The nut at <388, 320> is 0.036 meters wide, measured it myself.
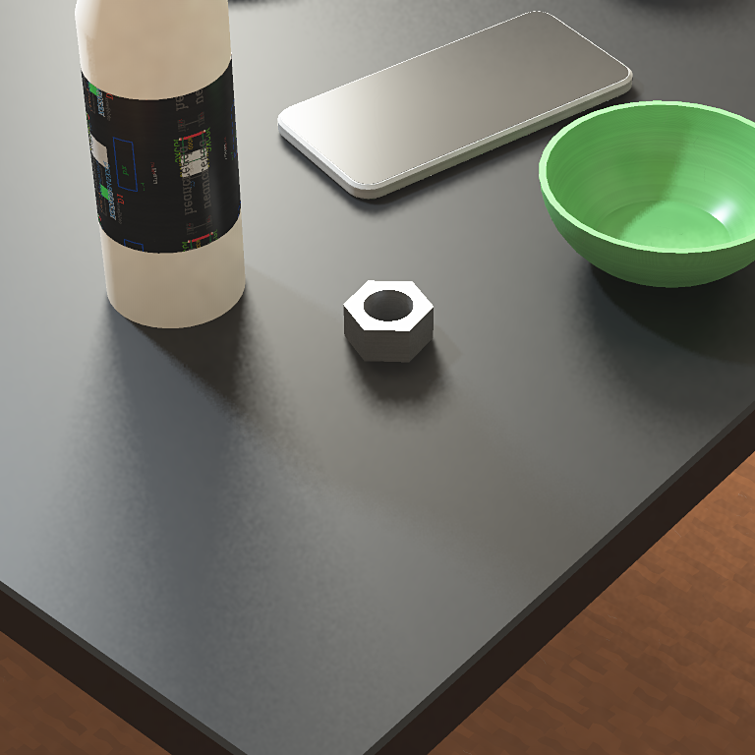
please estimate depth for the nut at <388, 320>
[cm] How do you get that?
Actual size: about 3.6 cm (your figure)
Endpoints: (344, 321), (433, 321)
Size in the image = 433 - 344 = 89 px
Focal length: about 2220 px
Depth = focal length * actual size / size in the image = 2220 * 3.6 / 89 = 89.8 cm
